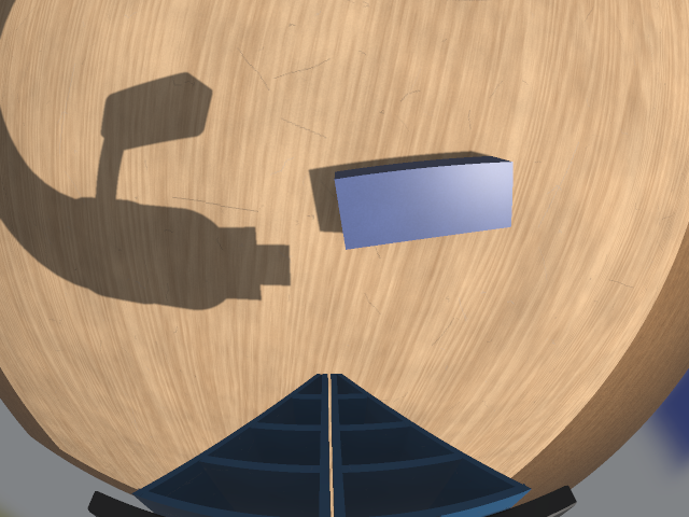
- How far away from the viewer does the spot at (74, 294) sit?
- 6.4 in or so.
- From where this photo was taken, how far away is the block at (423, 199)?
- About 4.7 in from the camera.
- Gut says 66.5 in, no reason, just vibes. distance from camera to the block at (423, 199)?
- Its depth is about 4.7 in.
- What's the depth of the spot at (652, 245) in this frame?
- 6 in from the camera.
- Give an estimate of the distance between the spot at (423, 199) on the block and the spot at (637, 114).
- 7.1 in
